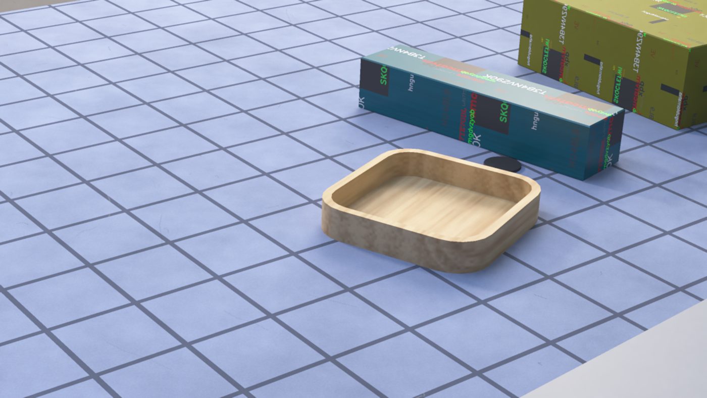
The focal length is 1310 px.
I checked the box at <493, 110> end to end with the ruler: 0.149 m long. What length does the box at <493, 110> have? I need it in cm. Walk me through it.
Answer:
Real span: about 14.9 cm (given)
So the length is 14.9 cm.
